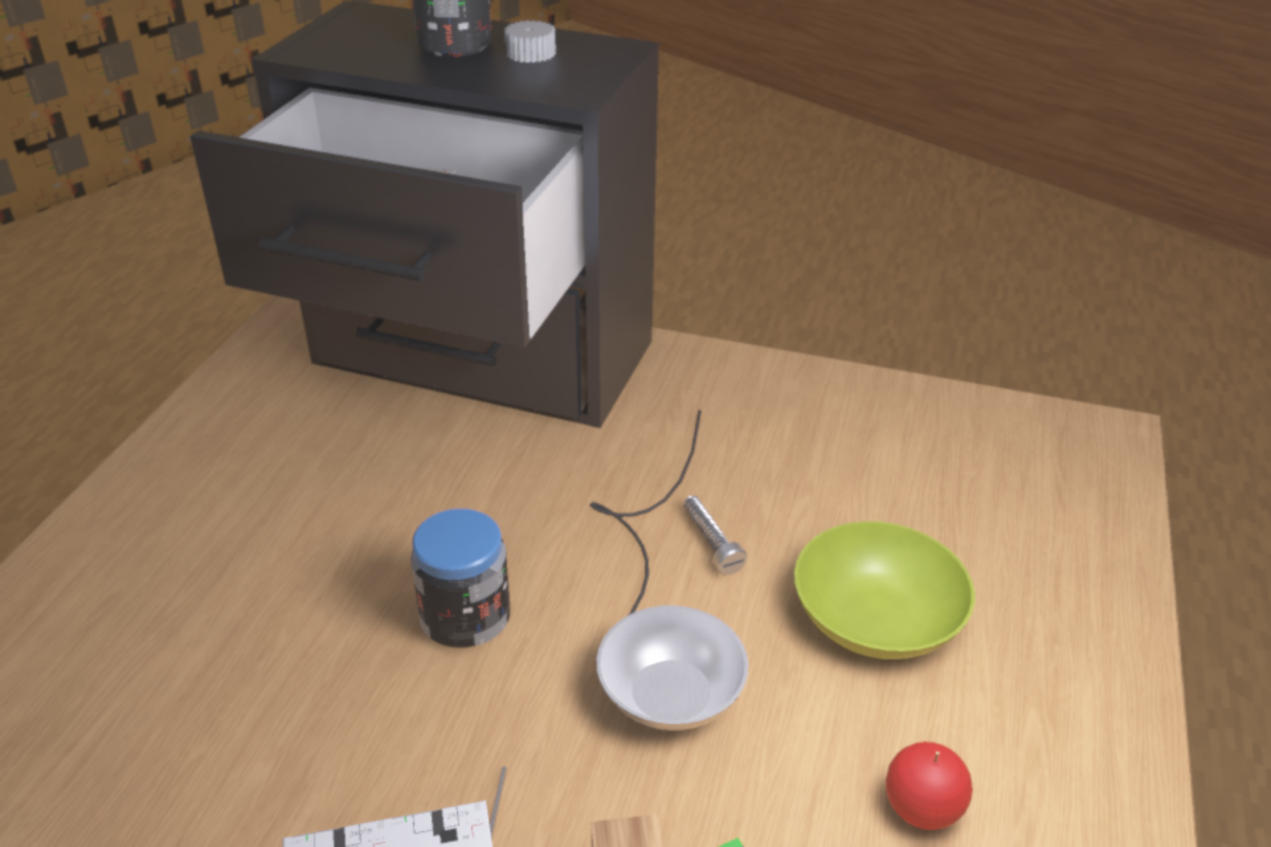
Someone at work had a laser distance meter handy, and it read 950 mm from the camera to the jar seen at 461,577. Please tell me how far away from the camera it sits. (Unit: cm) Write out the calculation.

Distance from the camera = 95.0 cm (your figure)
So the depth is 95.0 cm.
